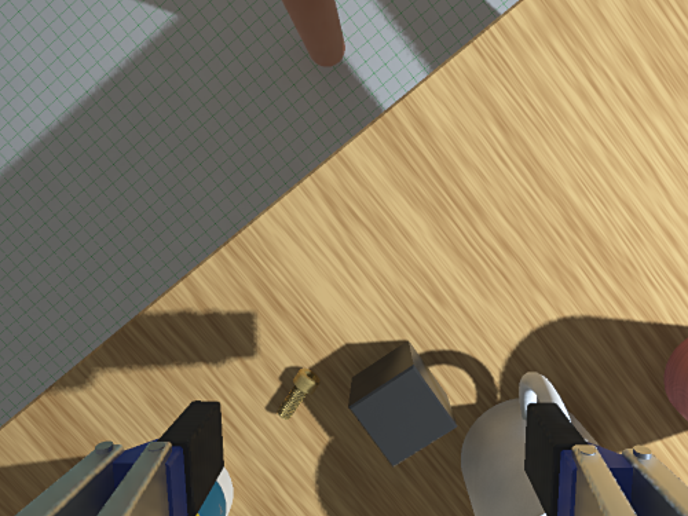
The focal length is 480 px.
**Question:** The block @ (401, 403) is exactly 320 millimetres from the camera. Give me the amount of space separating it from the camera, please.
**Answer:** 320 millimetres

